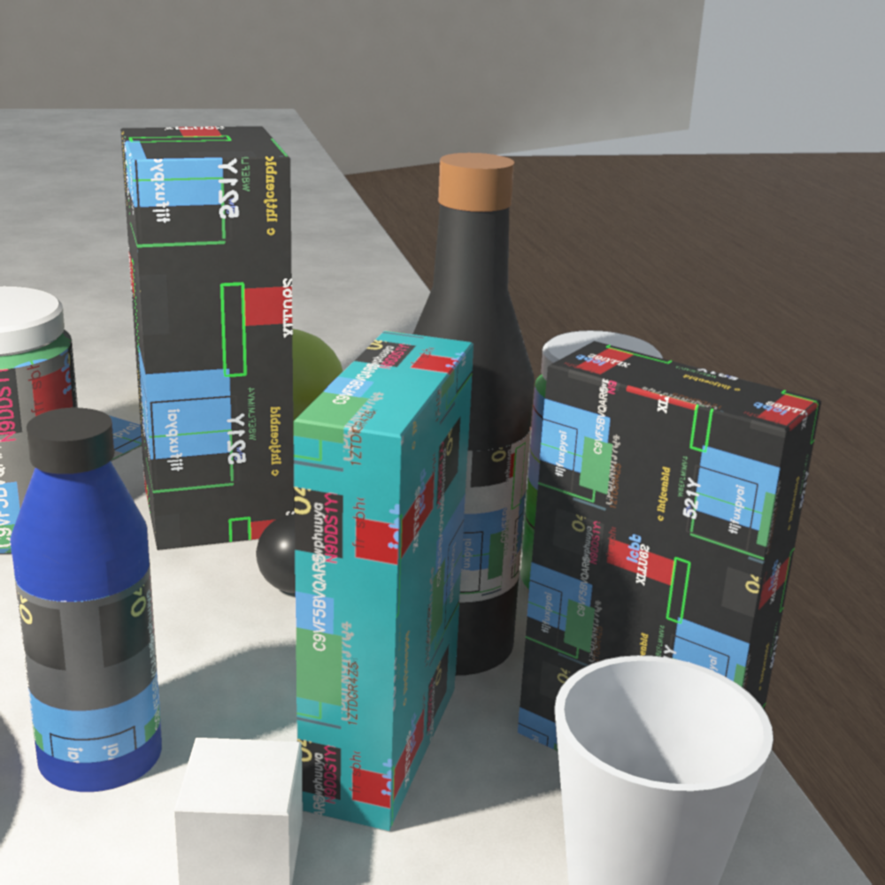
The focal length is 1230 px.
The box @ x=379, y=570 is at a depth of 42.9cm.
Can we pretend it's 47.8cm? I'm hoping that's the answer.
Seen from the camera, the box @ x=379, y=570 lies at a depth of 42.9cm.
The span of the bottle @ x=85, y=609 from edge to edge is 4.9cm.
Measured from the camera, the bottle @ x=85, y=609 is 45.4cm away.
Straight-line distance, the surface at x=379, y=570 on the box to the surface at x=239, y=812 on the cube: 9.7cm.
